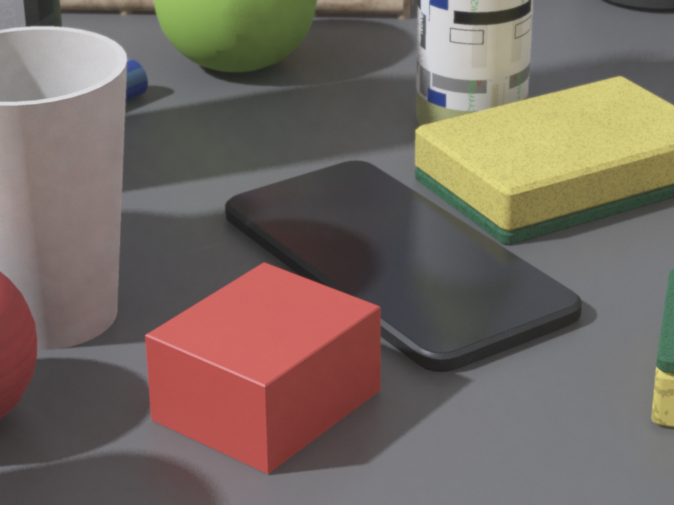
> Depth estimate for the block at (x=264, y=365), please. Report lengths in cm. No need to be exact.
59 centimeters
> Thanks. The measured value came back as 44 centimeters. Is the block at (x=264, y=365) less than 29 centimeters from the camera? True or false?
False
